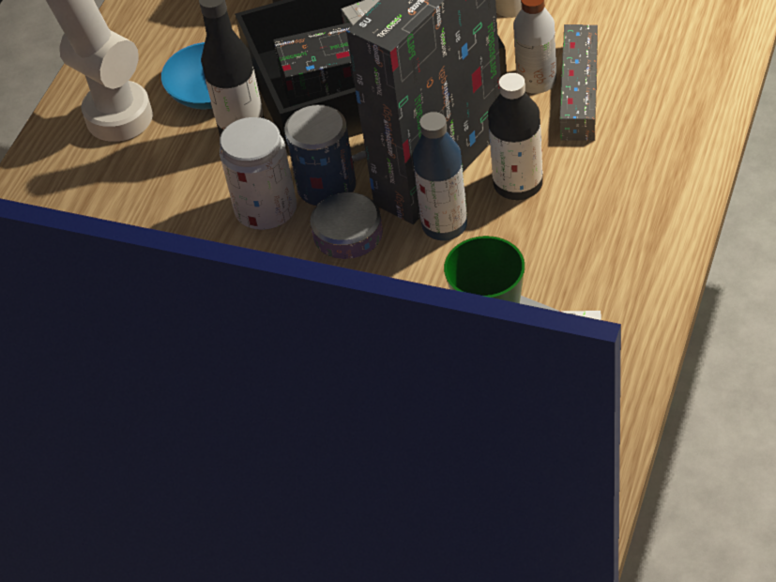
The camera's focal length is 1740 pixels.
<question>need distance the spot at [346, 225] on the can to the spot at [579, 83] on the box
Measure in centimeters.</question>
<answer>approx. 37cm</answer>
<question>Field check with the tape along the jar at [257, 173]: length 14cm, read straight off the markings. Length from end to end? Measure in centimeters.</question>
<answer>14cm</answer>
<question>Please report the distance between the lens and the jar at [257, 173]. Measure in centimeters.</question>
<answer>approx. 209cm</answer>
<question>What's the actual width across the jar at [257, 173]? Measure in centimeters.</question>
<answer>approx. 8cm</answer>
